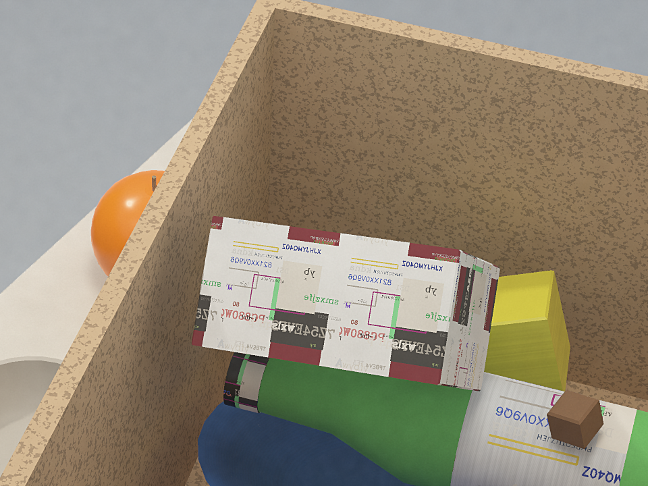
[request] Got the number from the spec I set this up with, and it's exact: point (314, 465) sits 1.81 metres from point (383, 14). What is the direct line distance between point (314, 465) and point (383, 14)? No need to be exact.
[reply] 1.81 metres.
